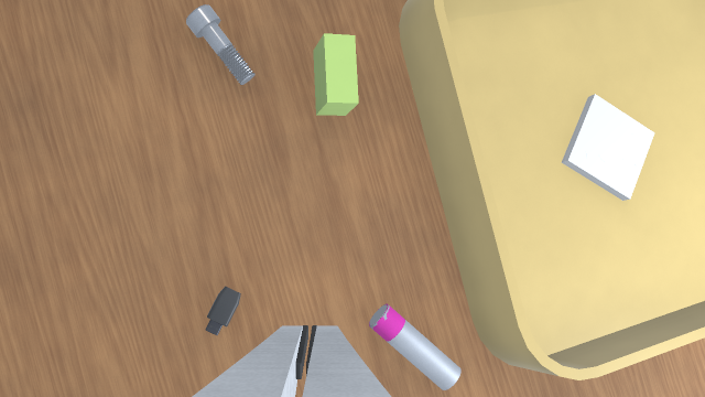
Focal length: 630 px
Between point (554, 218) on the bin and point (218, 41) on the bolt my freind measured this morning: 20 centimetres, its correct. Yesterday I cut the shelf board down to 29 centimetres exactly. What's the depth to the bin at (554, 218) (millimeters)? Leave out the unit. 345
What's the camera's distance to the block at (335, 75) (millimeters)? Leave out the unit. 297
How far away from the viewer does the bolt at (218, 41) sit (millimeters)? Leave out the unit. 295
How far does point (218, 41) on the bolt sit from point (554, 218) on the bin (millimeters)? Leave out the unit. 200
